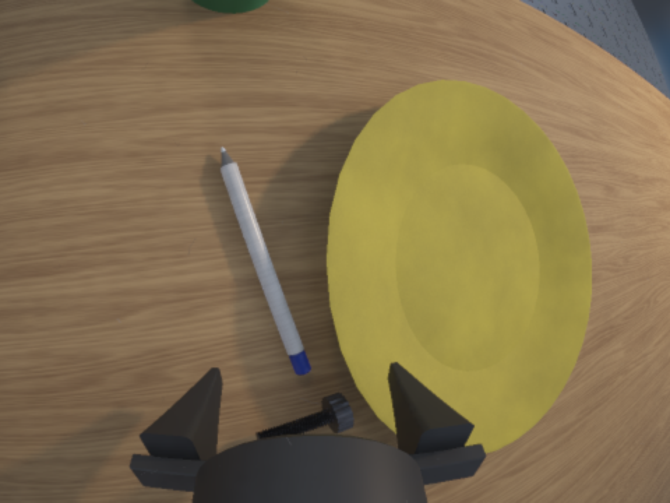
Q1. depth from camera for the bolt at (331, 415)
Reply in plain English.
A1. It's about 16.9 cm away.

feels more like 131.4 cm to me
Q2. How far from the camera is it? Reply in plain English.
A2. Maybe 16.9 cm.

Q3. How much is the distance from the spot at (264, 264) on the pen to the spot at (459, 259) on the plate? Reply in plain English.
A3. approx 11.7 cm

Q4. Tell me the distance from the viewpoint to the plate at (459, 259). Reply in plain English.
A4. 22 cm.

